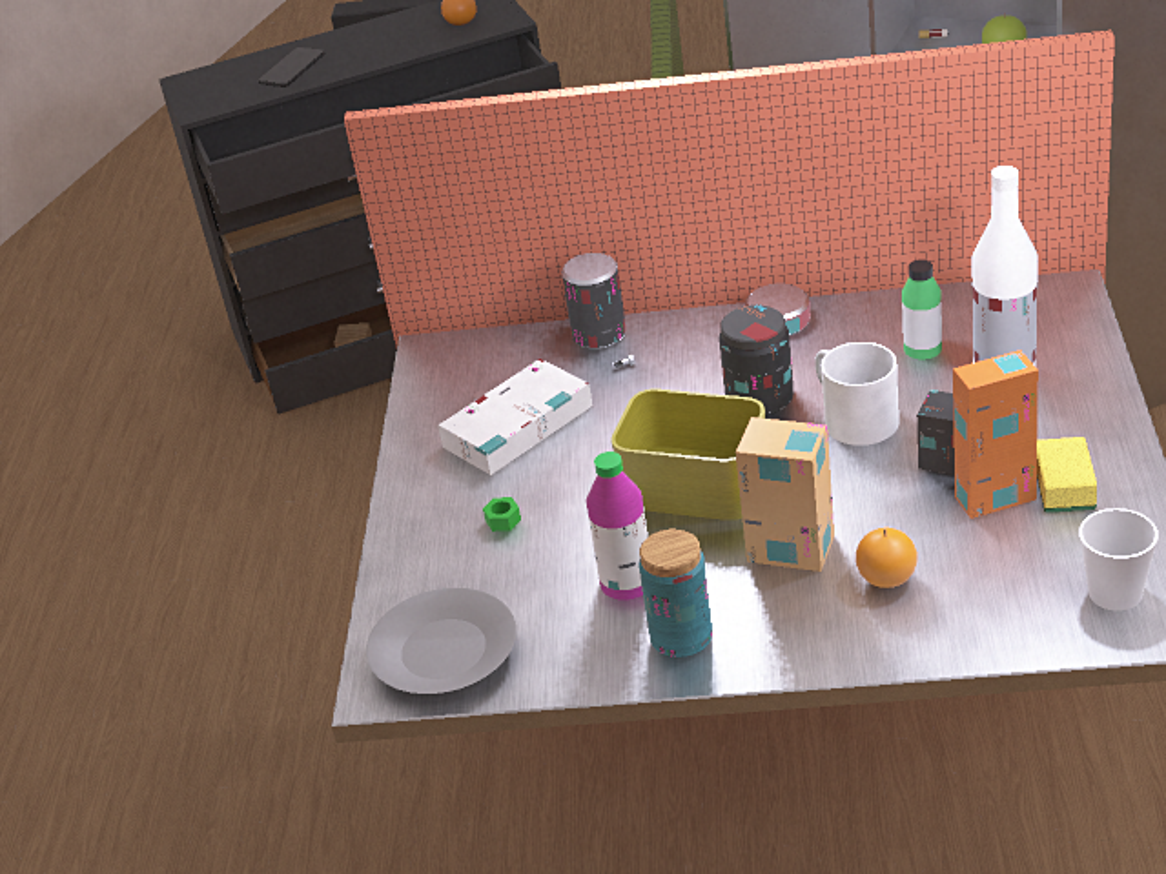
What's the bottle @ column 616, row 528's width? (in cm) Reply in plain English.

Measured across, the bottle @ column 616, row 528 comes to 6 centimetres.

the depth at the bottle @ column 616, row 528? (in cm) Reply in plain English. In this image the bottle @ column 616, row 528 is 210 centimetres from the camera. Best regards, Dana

Relative to the camera, the bottle @ column 616, row 528 sits at a depth of 210 centimetres.

